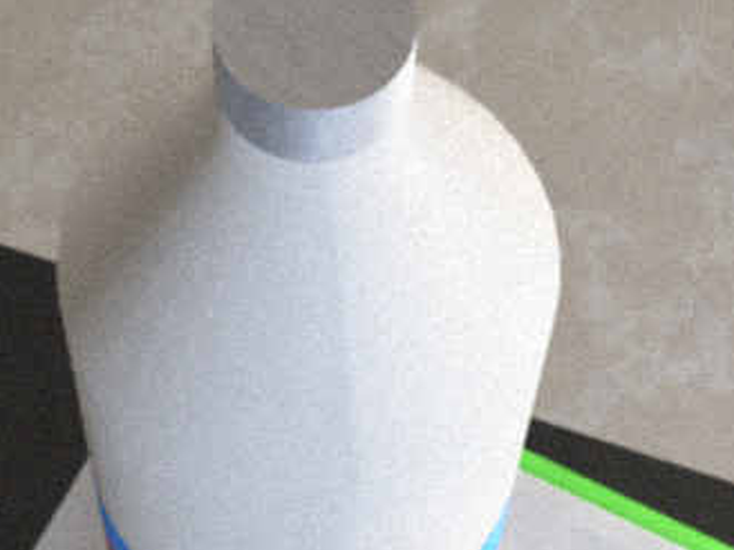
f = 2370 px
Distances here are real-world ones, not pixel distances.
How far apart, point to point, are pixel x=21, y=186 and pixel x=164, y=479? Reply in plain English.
Somewhere around 143.5 cm.
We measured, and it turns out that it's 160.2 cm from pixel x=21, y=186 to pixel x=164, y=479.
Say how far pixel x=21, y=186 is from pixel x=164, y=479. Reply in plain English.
That's given as 160.2 cm.
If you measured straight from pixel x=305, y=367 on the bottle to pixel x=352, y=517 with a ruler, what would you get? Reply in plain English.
4.4 cm
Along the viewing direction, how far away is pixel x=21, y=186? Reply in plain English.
203.5 cm from the camera.
